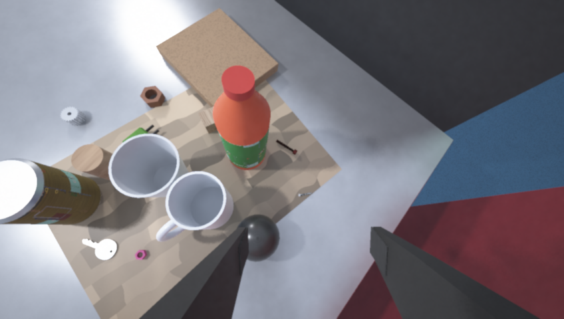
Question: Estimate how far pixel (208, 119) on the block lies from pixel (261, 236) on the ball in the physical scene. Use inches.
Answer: 8.3 inches.

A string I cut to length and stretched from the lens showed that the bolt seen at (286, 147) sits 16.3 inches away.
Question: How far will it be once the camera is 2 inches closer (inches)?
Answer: 14.3 inches.

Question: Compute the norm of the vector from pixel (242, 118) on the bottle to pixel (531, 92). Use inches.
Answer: 80.3 inches.

